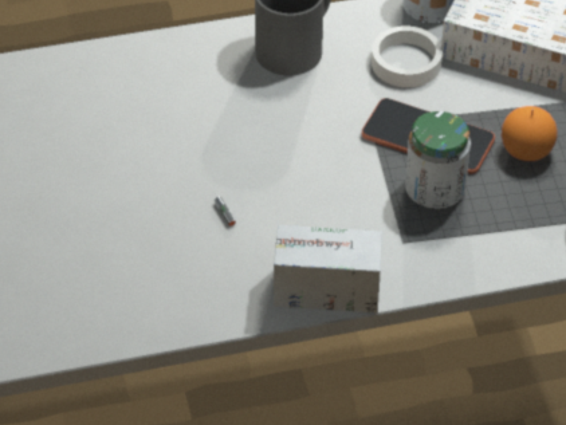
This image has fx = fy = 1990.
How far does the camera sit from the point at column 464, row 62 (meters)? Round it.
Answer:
2.6
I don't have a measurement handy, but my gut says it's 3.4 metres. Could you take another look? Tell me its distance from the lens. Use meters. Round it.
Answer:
2.6
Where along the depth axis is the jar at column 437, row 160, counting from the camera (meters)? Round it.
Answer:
2.4
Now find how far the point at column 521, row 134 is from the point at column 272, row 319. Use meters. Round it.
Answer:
0.4
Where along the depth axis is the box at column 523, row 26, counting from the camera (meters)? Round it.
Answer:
2.6
